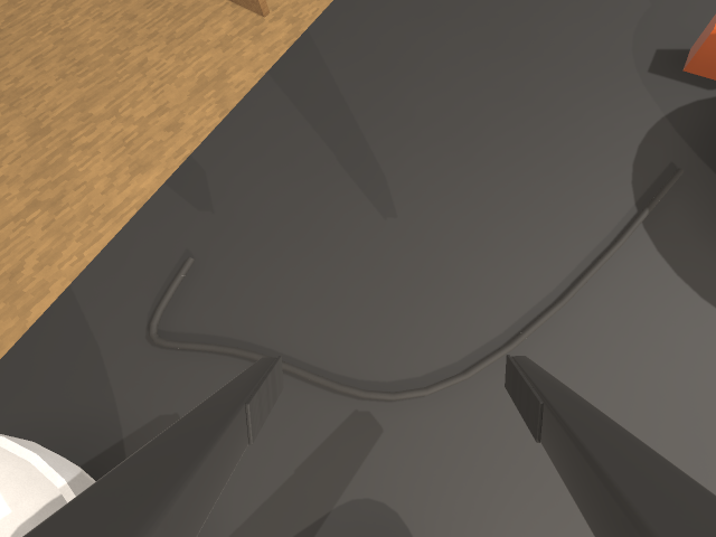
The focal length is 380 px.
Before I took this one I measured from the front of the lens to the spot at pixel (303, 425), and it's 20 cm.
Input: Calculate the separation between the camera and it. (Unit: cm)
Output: 20 cm
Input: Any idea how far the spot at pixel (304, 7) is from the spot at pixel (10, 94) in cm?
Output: 102.1 cm
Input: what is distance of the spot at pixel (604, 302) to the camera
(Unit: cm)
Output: 20.4 cm
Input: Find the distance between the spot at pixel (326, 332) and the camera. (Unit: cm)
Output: 21.9 cm
